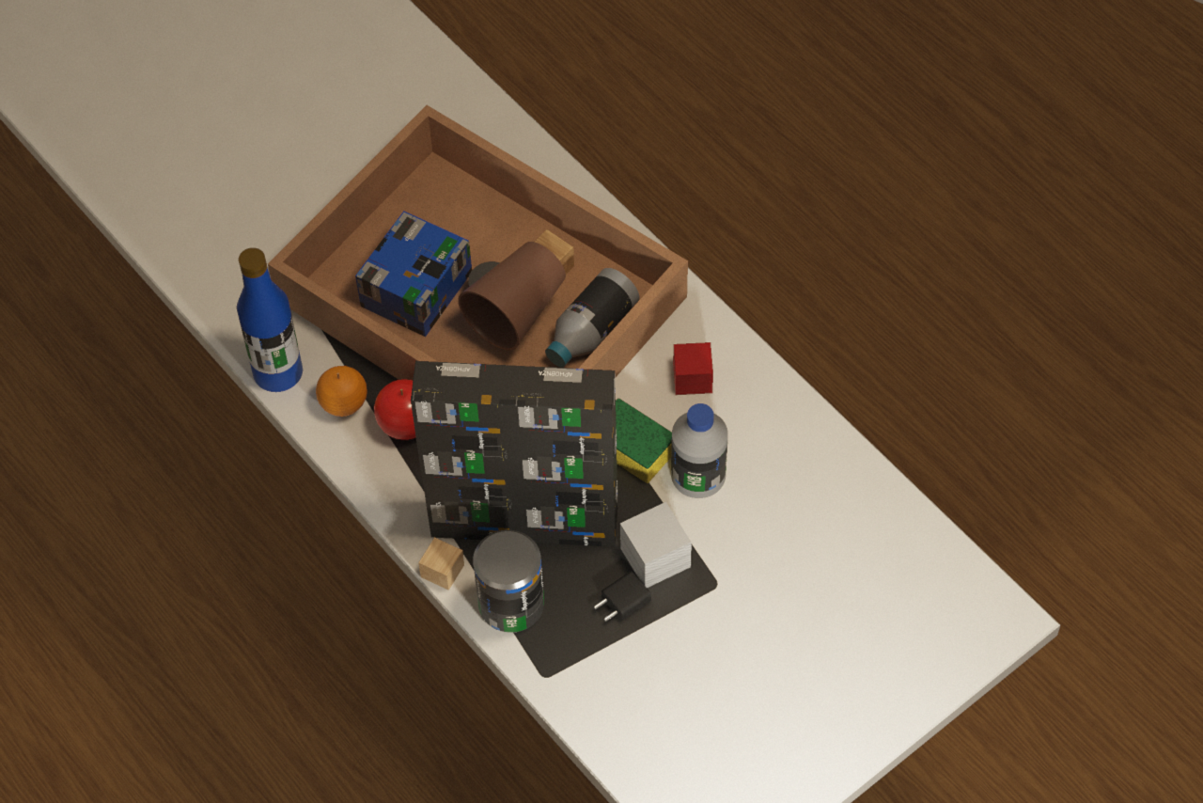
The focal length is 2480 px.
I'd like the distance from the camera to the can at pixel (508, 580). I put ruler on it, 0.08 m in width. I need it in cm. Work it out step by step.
True span = 8.0 cm (your figure)
Edge pixels: (475, 584), (541, 578)
Span in pixels = √((541 − 475)² + (584 − 578)²) = 66 px
Distance = focal length × true span ÷ span in pixels = 2480 × 8.0 ÷ 66 = 300.6 cm
